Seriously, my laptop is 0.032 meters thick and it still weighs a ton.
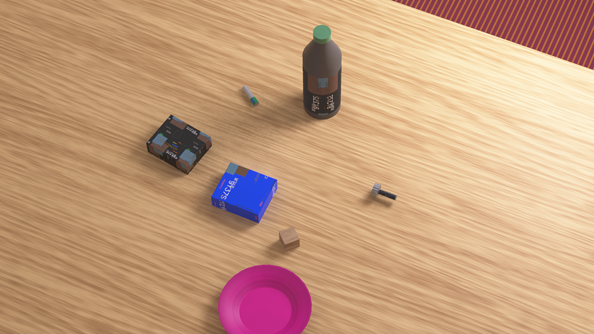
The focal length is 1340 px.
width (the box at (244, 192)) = 0.09 meters.
